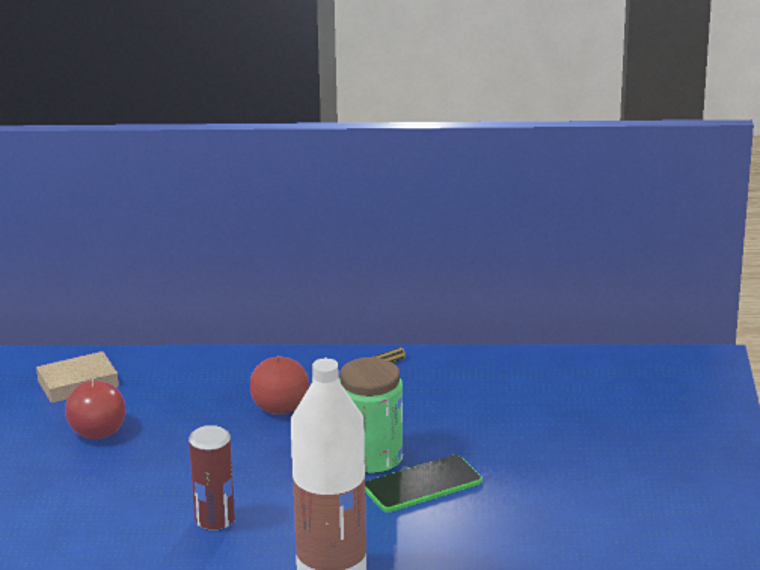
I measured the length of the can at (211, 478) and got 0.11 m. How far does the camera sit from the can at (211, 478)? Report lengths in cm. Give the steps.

Actual size ≈ 11.0 cm (your figure)
Opposite edges: (208, 425), (216, 529)
Size in the image = √((216 - 208)² + (529 - 425)²) = 104 px
Focal length ≈ 2160 px
Distance = focal length × actual size / size in the image = 2160 × 11.0 / 104 = 228.5 cm
